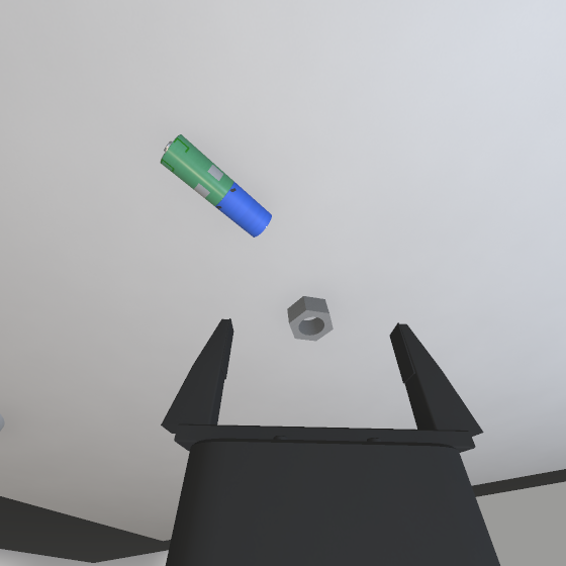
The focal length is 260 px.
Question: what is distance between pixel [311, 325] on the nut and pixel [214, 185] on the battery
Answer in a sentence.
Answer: It comes to 108 millimeters.

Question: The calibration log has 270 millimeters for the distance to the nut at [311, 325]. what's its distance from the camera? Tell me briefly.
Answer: 270 millimeters.

